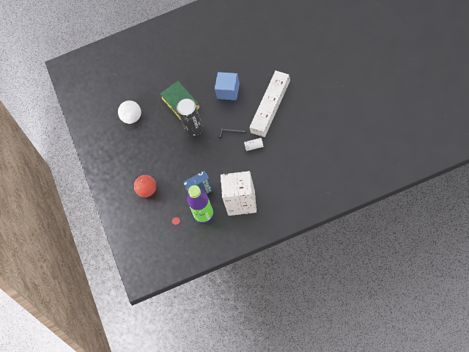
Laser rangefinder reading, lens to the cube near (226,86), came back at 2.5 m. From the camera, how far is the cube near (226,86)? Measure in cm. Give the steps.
Distance = 250.0 cm (your figure)
Answer: 250.0 cm
